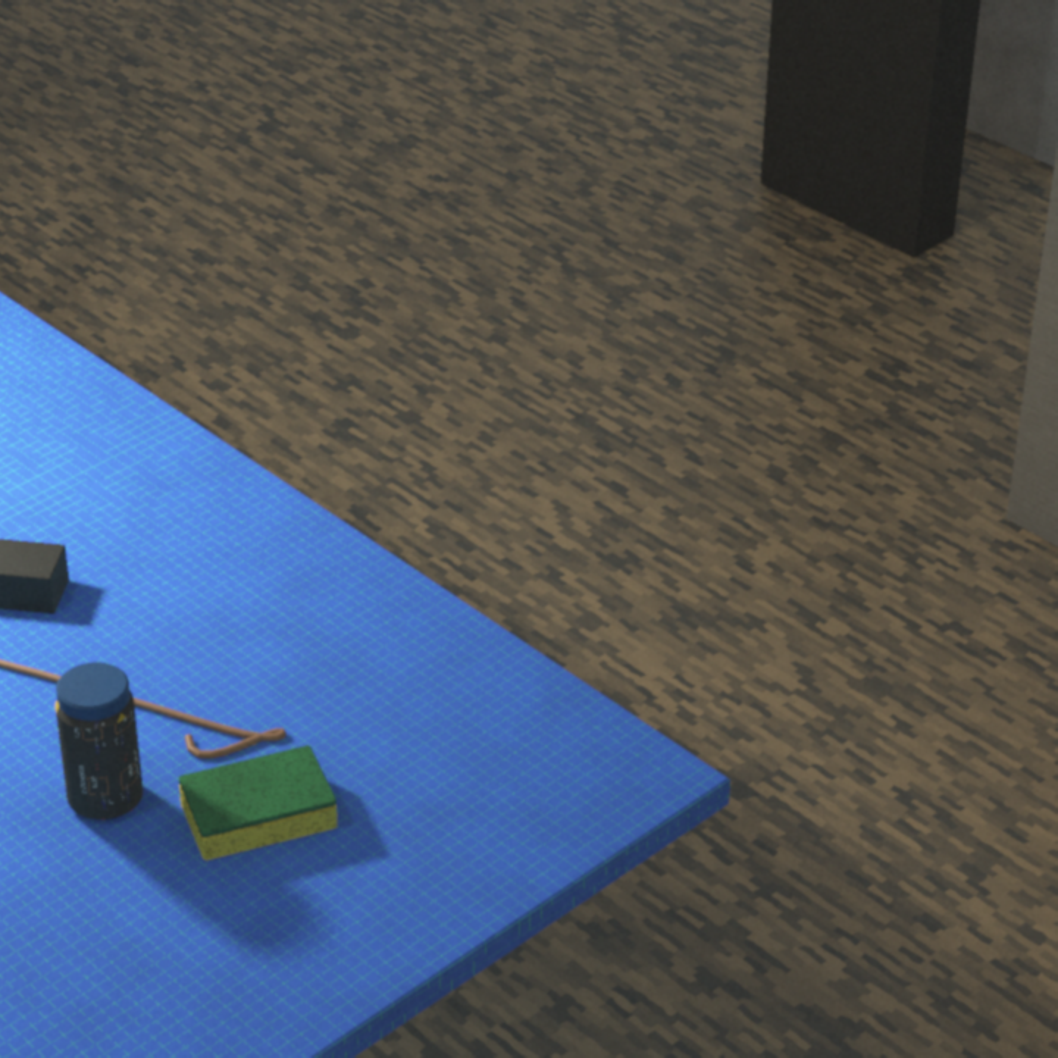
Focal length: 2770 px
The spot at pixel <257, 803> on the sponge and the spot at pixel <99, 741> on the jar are 13 centimeters apart.
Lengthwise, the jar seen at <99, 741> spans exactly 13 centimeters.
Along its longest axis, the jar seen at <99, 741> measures 13 centimeters.
